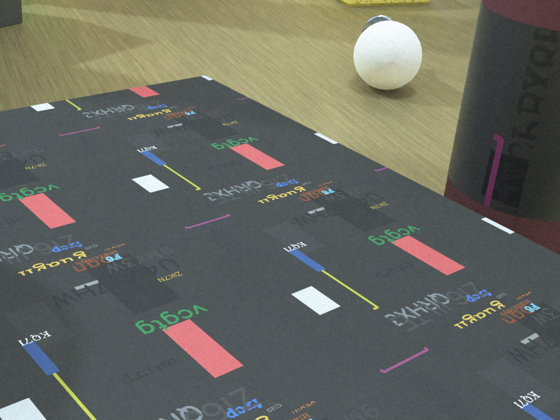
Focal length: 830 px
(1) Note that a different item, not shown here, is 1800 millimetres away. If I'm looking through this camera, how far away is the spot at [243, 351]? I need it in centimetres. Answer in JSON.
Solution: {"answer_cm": 15.2}
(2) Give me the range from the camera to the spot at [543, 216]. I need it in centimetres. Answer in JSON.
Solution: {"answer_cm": 22.1}
